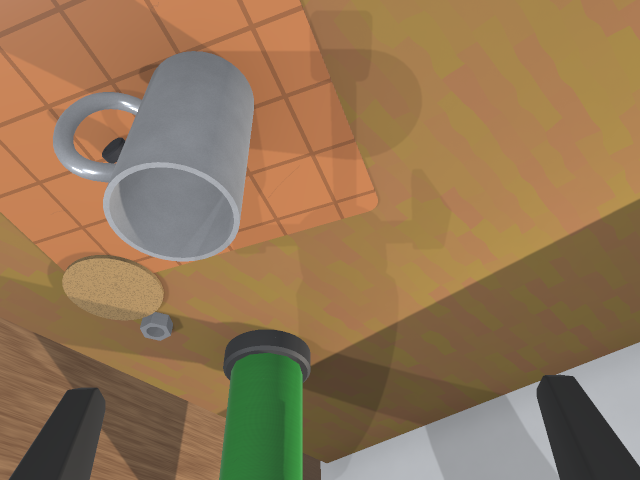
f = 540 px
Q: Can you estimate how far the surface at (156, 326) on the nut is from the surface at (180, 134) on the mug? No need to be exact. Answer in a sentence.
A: The segment joining the surface at (180, 134) on the mug and the surface at (156, 326) on the nut has a length of 29 centimeters.
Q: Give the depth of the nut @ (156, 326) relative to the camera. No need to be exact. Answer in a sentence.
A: Relative to the camera, the nut @ (156, 326) sits at a depth of 51 centimeters.
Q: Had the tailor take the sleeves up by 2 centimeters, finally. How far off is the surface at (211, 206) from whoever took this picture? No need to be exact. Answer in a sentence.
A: The camera sees the surface at (211, 206) at a depth of 33 centimeters.
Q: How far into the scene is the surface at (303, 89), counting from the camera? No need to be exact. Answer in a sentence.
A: The camera sees the surface at (303, 89) at a depth of 35 centimeters.
